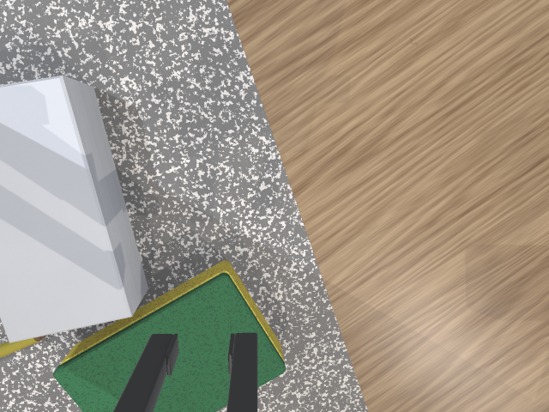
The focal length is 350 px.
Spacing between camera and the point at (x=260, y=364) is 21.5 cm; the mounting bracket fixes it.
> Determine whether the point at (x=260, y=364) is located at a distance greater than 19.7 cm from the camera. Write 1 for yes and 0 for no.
1
